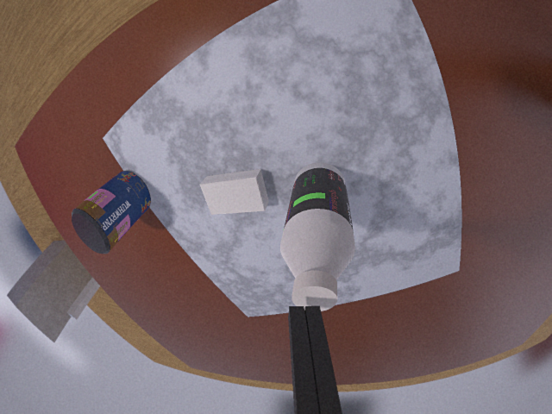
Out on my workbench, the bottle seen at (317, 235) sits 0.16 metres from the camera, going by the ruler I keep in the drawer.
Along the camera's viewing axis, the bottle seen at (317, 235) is 0.16 metres out.
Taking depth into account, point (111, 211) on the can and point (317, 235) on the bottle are 0.25 metres apart.
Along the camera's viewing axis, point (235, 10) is 0.17 metres out.
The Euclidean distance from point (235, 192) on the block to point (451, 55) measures 0.28 metres.
